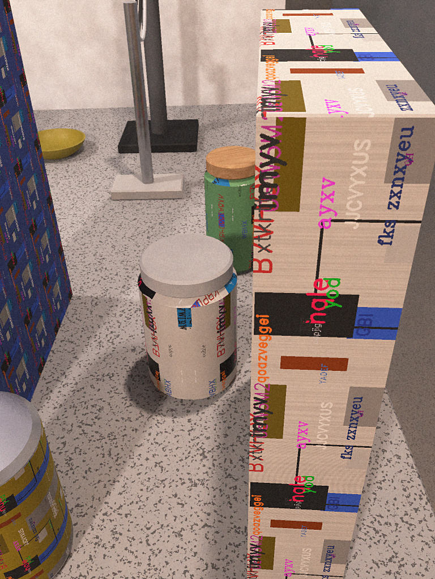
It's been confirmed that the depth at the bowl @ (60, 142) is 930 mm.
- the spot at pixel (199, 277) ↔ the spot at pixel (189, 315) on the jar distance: 29 mm.
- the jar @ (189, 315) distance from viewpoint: 401 mm.
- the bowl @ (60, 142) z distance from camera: 930 mm.
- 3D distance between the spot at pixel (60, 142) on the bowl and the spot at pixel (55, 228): 456 mm.
